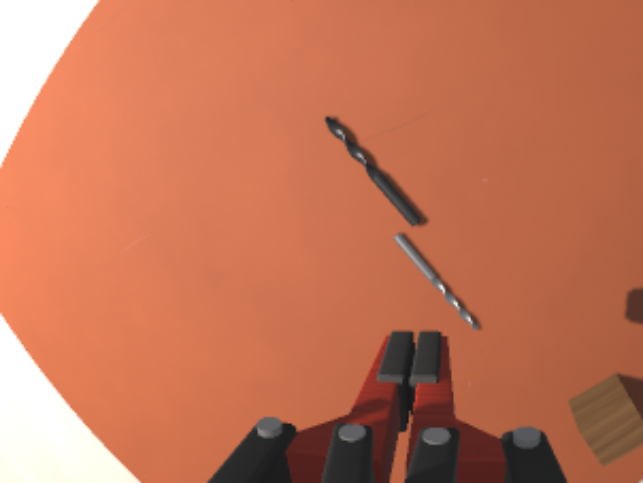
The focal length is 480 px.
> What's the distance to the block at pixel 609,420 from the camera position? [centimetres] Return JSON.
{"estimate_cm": 18.3}
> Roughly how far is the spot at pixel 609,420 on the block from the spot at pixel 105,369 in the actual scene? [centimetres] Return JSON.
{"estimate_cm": 29.7}
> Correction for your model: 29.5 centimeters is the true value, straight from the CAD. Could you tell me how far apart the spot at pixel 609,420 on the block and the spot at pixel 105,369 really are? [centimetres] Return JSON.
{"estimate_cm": 29.5}
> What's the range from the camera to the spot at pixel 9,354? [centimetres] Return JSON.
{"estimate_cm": 33.1}
